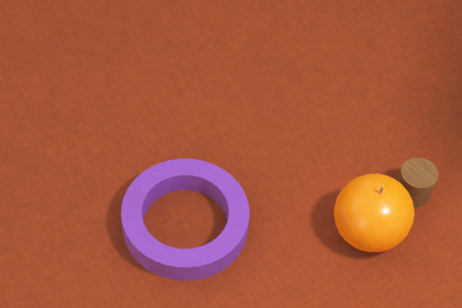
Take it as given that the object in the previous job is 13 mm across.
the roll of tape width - 110 mm
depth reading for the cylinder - 820 mm
